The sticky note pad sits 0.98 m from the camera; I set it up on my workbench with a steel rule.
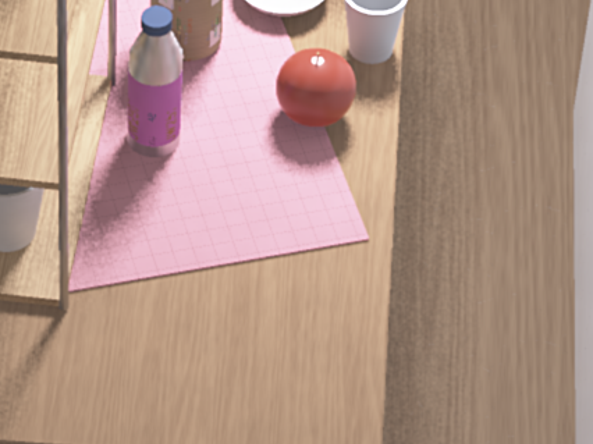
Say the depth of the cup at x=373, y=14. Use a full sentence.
Measured from the camera, the cup at x=373, y=14 is 3.11 m away.
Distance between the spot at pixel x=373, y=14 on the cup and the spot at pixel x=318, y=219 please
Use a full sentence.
A straight line from the spot at pixel x=373, y=14 on the cup to the spot at pixel x=318, y=219 would be 0.23 m long.
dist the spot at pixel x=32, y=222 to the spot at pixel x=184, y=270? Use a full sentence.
The 3D distance between the spot at pixel x=32, y=222 and the spot at pixel x=184, y=270 comes to 0.15 m.
